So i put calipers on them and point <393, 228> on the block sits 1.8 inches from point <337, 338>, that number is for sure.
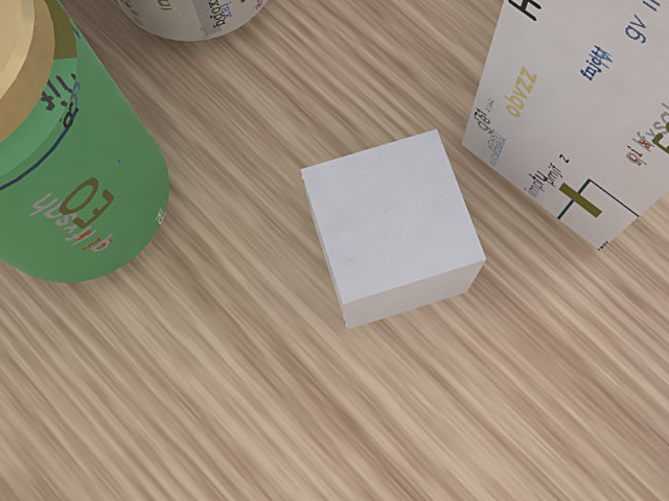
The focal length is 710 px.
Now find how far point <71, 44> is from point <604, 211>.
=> Straight line: 5.4 inches.
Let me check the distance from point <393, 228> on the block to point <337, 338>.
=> According to the information above, 1.8 inches.
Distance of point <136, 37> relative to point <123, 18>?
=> I get 0.3 inches.
